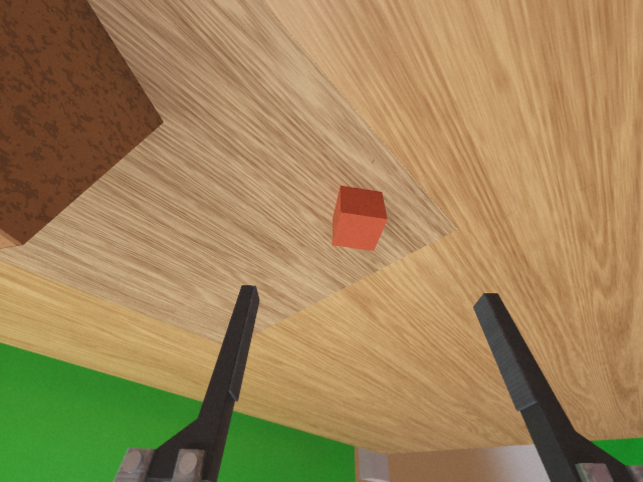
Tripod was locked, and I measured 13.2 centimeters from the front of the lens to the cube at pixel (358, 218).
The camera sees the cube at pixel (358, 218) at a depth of 13.2 centimeters.
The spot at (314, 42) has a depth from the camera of 10.3 centimeters.
